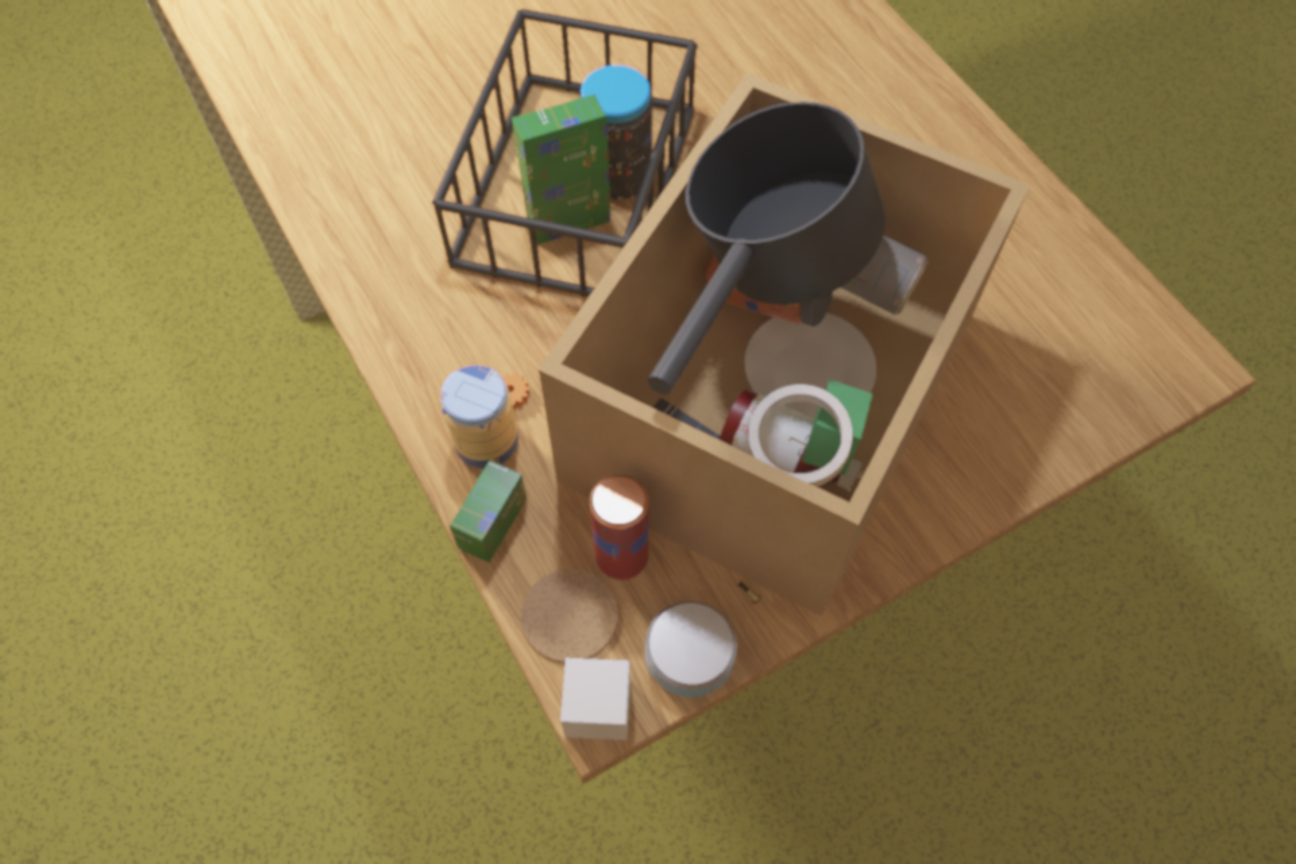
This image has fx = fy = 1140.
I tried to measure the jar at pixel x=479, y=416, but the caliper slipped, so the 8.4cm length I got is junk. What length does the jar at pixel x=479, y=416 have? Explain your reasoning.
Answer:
Depth ≈ 112.5 cm
Opposite edges: (467, 366), (489, 459)
Apparent size = √((489 − 467)² + (459 − 366)²) = 96 px
True size = depth × apparent size ÷ focal length = 112.5 × 96 ÷ 1140 = 9.5 cm
